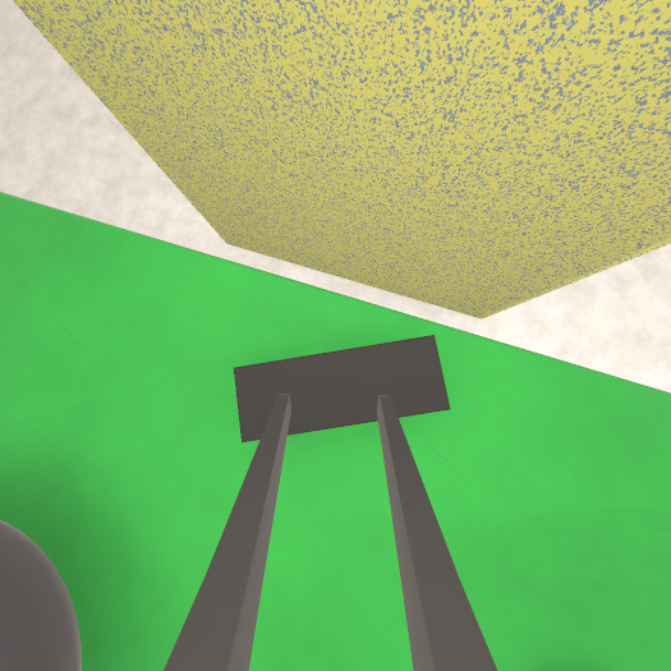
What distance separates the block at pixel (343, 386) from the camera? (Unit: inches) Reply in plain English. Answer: The block at pixel (343, 386) sits about 5.1 inches away.
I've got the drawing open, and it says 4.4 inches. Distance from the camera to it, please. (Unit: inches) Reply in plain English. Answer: That's 4.4 inches.
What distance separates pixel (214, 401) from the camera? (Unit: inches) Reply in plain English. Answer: That's 5.1 inches.
